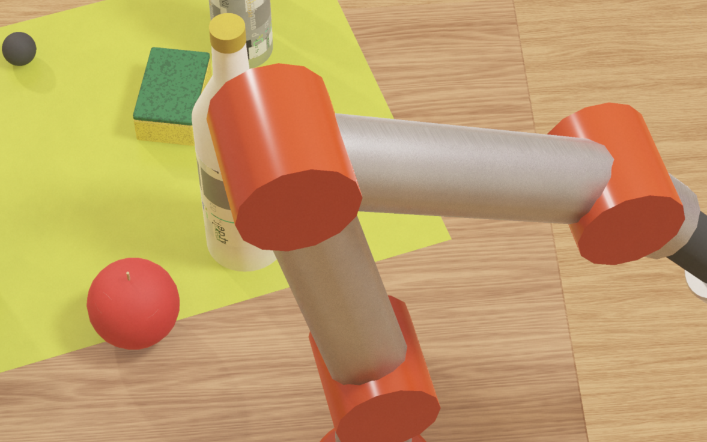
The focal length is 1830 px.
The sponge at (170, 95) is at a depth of 1.81 metres.
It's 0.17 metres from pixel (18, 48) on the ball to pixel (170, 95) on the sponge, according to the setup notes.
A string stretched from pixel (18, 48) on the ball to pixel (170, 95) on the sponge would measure 0.17 metres.
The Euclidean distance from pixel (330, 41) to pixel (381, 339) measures 0.61 metres.
